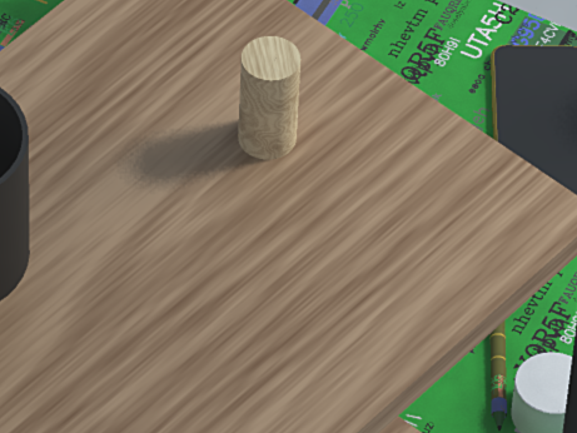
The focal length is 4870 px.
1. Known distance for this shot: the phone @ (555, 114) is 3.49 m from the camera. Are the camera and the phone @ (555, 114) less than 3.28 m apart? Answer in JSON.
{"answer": false}
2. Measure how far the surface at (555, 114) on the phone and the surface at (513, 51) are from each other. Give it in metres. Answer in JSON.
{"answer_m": 0.07}
